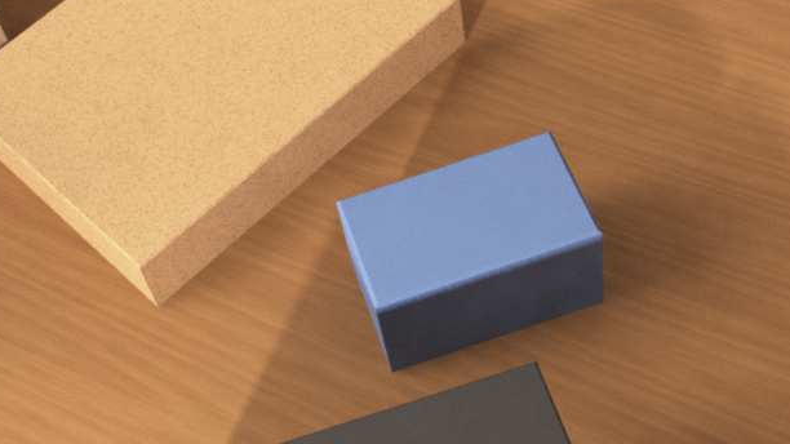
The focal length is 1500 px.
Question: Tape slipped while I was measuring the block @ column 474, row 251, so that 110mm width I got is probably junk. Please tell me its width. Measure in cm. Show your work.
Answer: Depth: about 51.3 cm
Edge pixels: (362, 288), (591, 211)
Apparent size = sqrt((591 - 362)^2 + (288 - 211)^2) = 242 px
Physical size = depth * apparent size / focal length = 51.3 * 242 / 1500 = 8.3 cm
